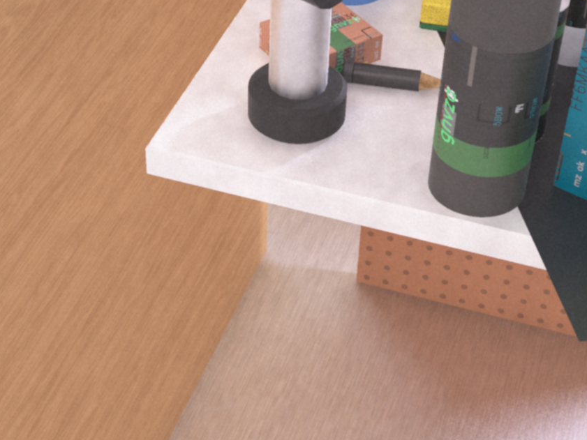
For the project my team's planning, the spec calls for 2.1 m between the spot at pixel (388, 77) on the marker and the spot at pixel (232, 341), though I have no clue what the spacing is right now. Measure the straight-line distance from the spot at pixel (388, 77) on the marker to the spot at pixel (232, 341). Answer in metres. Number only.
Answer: 1.104
